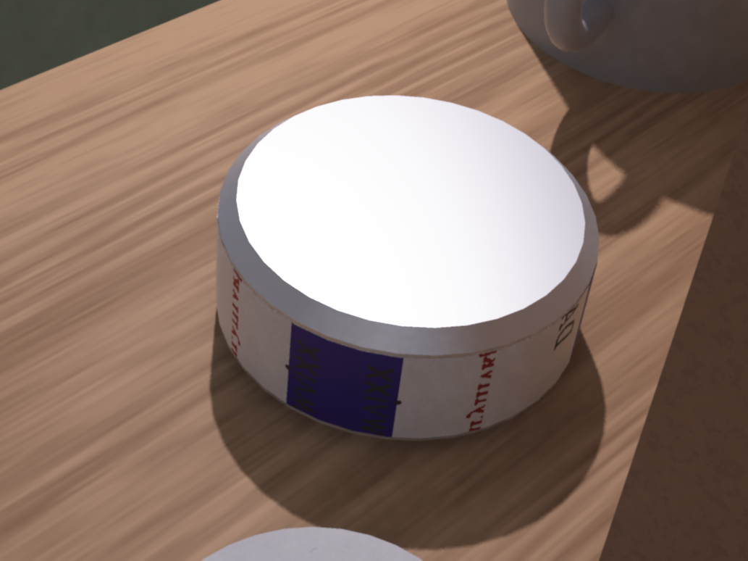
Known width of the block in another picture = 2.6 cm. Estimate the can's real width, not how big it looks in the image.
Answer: Something like 8.1 cm.
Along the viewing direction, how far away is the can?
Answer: Depth: 29.9 cm.
